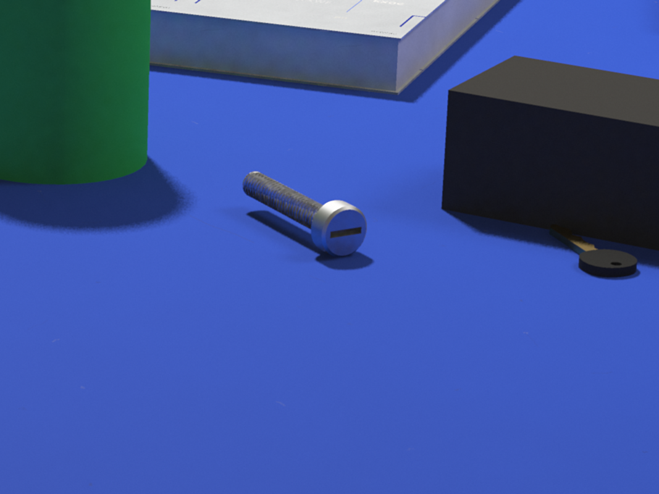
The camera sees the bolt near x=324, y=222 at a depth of 103 cm.
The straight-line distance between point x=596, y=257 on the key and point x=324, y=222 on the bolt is 10 cm.
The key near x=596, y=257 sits 104 cm from the camera.
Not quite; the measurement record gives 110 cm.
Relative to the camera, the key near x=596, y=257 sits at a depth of 110 cm.
